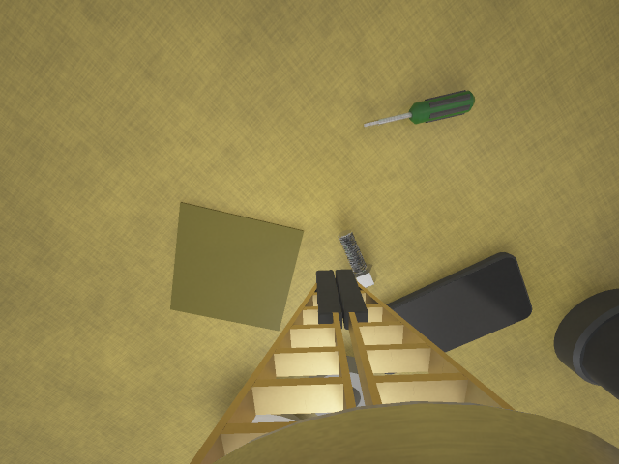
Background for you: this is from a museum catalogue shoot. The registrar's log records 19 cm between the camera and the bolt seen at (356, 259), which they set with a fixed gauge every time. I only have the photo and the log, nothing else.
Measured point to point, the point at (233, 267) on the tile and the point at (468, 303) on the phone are 20 cm apart.
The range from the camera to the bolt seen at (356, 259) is 19 cm.
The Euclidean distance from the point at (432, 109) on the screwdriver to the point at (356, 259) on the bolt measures 11 cm.
